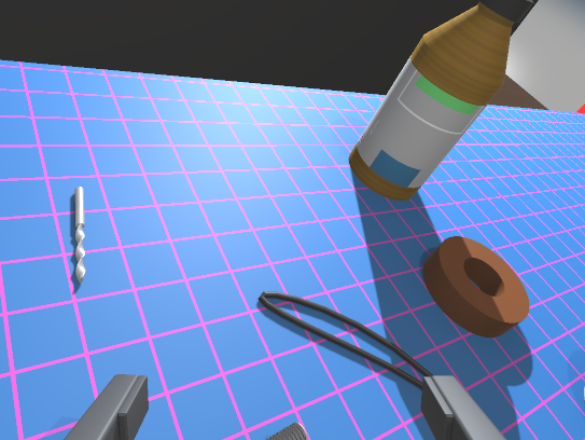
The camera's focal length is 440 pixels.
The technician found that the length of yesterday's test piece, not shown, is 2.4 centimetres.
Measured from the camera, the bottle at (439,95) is 29.1 centimetres away.
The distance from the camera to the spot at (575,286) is 37.3 centimetres.
